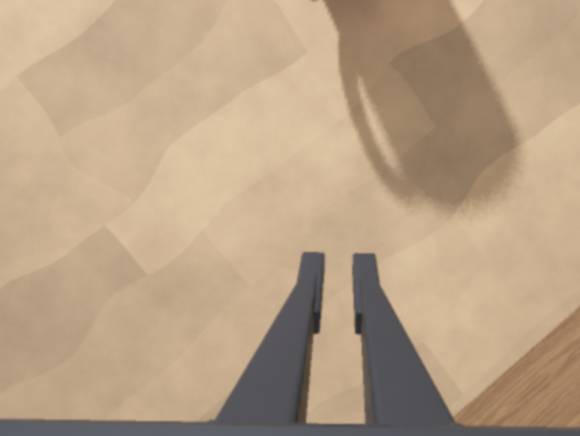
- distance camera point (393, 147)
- 256 millimetres
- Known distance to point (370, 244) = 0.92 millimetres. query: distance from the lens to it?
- 0.92 millimetres can't be right. It looks like about 266 millimetres.
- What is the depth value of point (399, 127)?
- 254 millimetres
